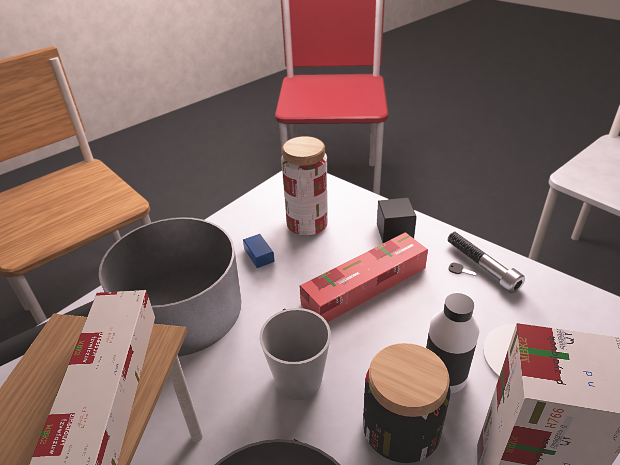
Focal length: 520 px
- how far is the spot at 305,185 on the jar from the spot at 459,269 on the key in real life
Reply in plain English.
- From the spot at 459,269 on the key to the spot at 305,185 on the jar it is 257 millimeters.
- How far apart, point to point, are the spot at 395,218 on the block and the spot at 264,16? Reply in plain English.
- The distance from the spot at 395,218 on the block to the spot at 264,16 is 2849 millimeters.
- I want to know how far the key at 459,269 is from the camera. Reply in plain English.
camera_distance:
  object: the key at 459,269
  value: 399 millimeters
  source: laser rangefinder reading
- Measured from the camera, the key at 459,269 is 399 millimeters away.
